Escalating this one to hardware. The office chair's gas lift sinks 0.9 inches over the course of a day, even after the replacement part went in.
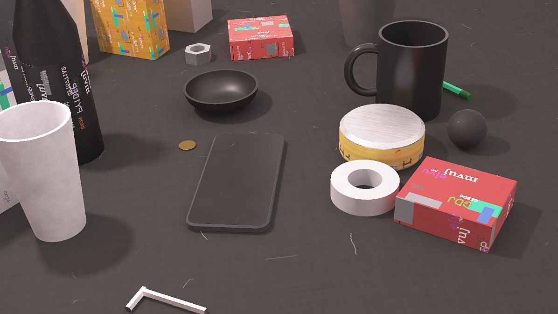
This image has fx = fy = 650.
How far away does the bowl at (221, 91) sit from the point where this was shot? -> Approximately 30.9 inches.
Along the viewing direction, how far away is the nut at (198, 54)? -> Approximately 33.6 inches.
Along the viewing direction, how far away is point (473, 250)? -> Approximately 21.4 inches.
